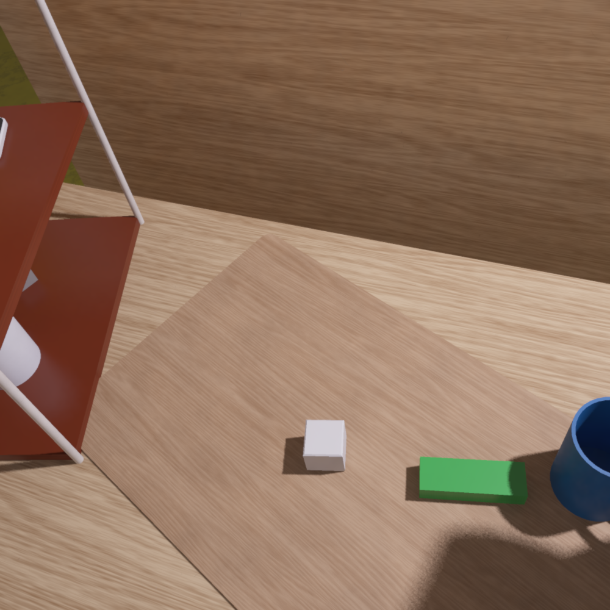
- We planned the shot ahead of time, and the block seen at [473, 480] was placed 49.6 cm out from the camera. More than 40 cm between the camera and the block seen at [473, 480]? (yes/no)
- yes
